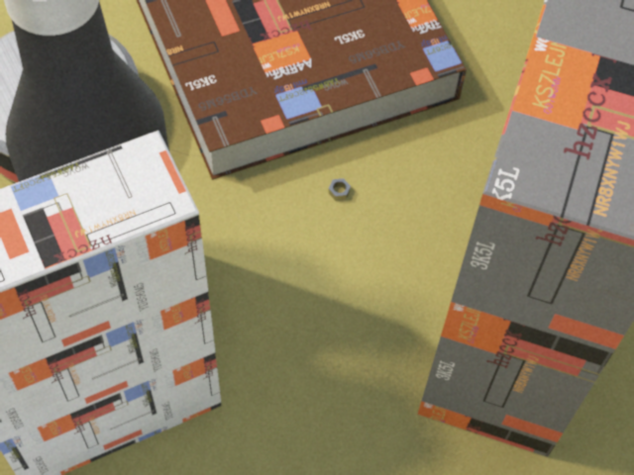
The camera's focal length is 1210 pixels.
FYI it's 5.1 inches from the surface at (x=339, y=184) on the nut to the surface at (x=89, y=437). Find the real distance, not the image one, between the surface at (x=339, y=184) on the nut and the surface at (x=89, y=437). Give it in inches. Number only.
5.1
